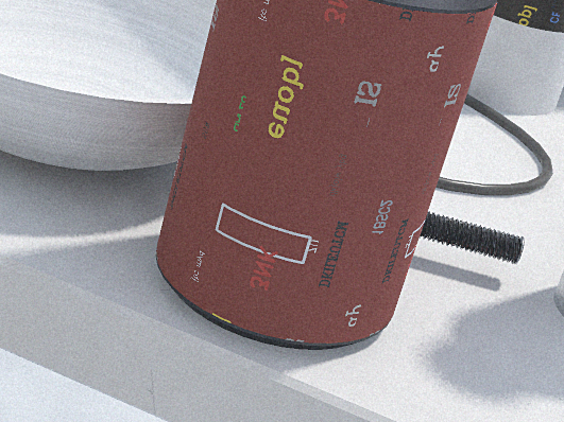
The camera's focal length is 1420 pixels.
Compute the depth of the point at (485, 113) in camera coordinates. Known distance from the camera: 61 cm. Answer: 61 cm
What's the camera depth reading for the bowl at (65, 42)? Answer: approximately 53.2 cm
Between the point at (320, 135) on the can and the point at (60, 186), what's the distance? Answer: approximately 11.9 cm
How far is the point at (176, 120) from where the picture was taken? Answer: approximately 42.8 cm
